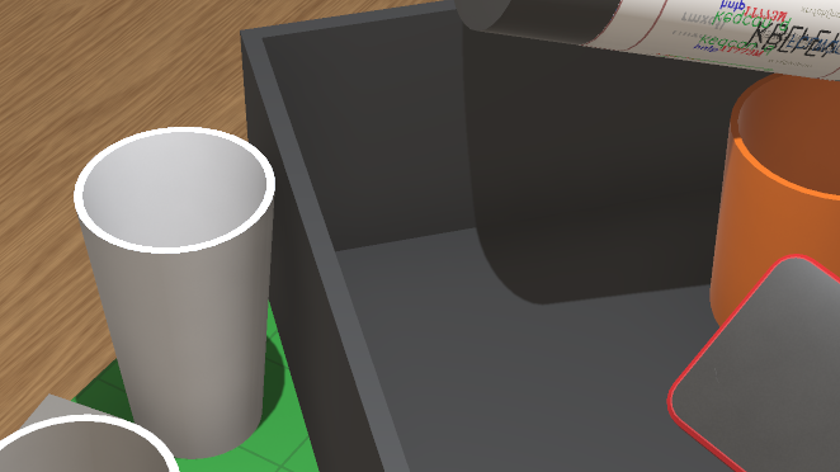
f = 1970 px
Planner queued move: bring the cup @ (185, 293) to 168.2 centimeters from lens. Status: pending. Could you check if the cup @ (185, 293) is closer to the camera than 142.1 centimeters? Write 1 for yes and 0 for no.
1
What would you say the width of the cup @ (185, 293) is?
Around 6.2 centimeters.
